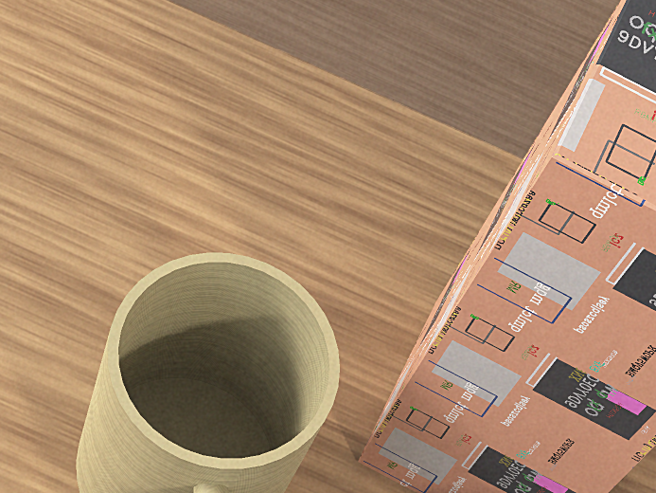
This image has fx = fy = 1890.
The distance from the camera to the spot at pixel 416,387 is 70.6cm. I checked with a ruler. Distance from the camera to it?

70.6cm

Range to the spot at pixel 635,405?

~64.9cm

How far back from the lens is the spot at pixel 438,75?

~197.4cm

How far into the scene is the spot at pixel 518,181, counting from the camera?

~66.8cm

